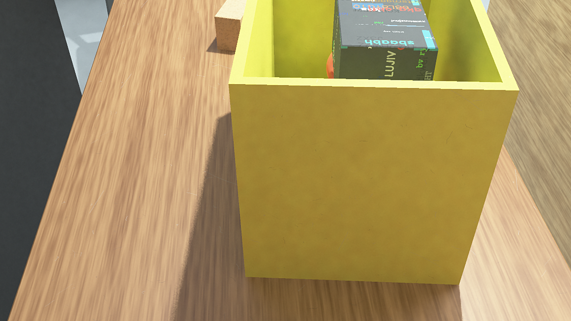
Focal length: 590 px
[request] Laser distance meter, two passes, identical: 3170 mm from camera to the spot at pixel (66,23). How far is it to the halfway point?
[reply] 1585 mm
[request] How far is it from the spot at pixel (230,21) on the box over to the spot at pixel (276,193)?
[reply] around 537 mm
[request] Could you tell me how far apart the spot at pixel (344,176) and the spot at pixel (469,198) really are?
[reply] around 133 mm
